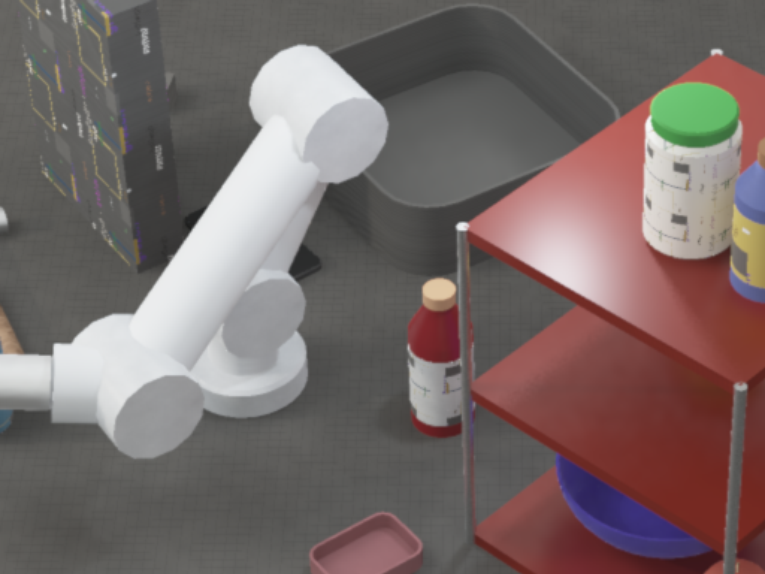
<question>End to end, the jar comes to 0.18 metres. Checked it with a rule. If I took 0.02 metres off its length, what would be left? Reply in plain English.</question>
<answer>That would be 0.16 metres.</answer>
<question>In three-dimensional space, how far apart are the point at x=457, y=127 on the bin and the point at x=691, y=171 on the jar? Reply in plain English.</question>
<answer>It comes to 1.06 metres.</answer>
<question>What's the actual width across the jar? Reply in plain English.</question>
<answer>0.09 metres wide.</answer>
